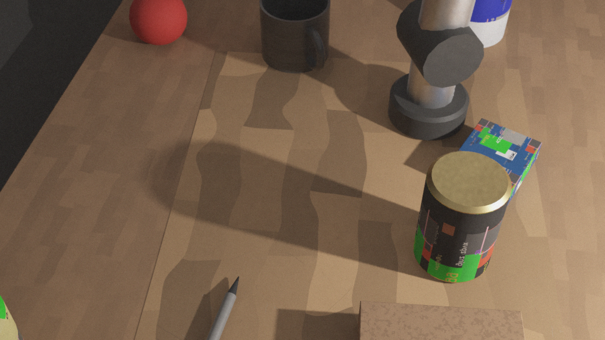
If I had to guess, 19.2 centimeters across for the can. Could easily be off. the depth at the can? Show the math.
Actual size ≈ 7.1 cm
Edge pixels: (420, 205), (499, 228)
Size in the image = √((499 − 420)² + (228 − 205)²) = 82 px
Focal length ≈ 740 px
Depth = focal length × actual size ÷ size in the image = 740 × 7.1 ÷ 82 = 64.1 cm
